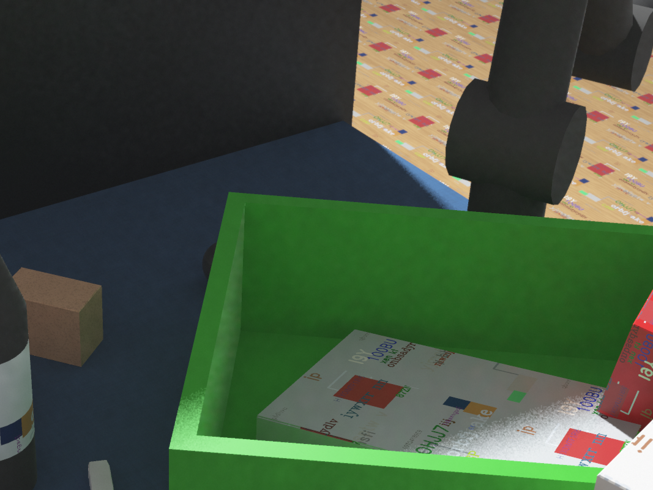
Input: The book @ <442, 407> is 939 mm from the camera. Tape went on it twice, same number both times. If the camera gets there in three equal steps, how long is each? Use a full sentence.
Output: That comes to 313 mm.
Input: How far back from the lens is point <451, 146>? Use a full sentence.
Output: The distance between the lens and point <451, 146> is 1073 mm.
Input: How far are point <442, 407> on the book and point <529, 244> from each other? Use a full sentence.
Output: A straight line from point <442, 407> on the book to point <529, 244> would be 160 mm long.
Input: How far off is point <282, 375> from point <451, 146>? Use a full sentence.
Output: The direct distance between point <451, 146> and point <282, 375> works out to 223 mm.
